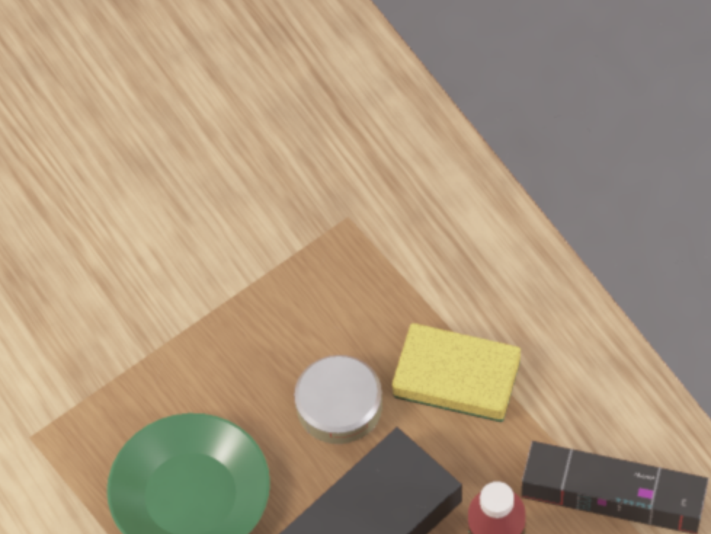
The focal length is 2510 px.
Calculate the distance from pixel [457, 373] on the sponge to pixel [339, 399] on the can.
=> ~0.12 metres
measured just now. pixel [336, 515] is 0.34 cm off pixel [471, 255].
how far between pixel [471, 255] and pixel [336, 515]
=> About 0.34 metres, going by the photo. Is 0.34 cm a typo?
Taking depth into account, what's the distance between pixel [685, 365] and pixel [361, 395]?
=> It comes to 0.82 metres.
